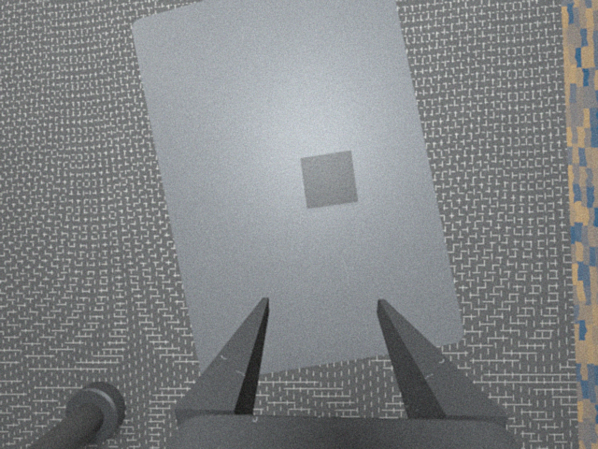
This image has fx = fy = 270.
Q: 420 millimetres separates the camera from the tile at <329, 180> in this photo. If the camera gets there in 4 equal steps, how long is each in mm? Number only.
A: 105
